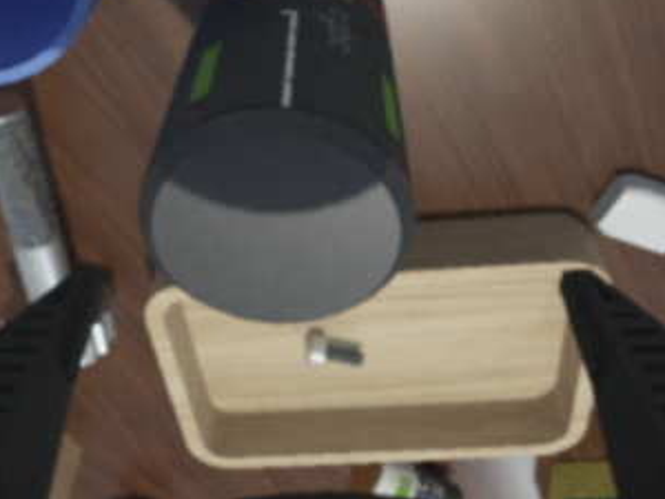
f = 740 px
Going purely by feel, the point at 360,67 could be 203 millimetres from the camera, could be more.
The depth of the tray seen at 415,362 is 385 millimetres.
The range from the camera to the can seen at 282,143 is 156 millimetres.
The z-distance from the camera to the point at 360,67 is 183 millimetres.
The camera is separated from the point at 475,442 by 388 millimetres.
